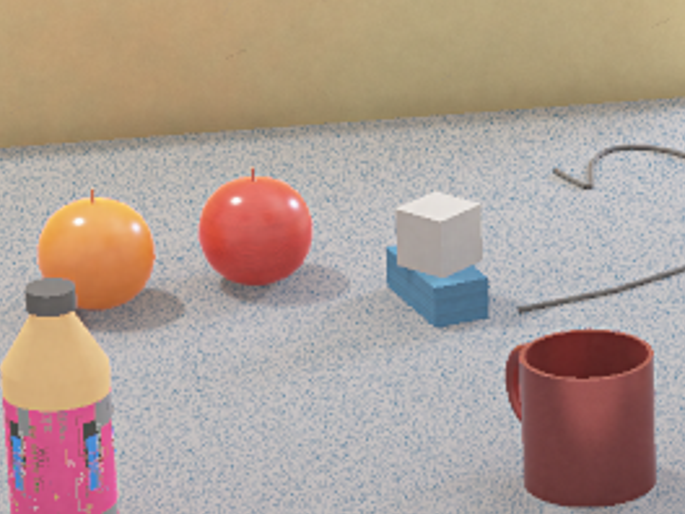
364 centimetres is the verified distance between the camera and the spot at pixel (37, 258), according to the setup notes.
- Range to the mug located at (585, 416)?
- Roughly 319 centimetres.
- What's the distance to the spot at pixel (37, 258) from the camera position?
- 364 centimetres.
